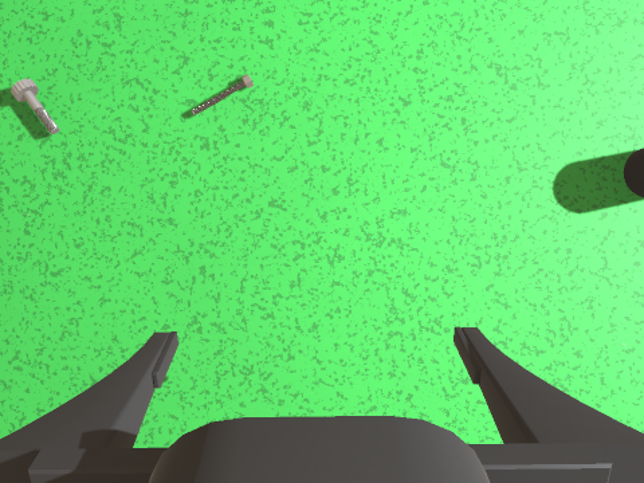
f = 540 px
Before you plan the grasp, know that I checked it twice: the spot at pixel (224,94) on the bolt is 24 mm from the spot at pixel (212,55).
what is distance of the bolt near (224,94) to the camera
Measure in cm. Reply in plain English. It's 28.1 centimeters away.
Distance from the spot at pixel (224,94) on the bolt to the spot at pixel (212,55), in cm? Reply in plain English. It's 2.4 centimeters.
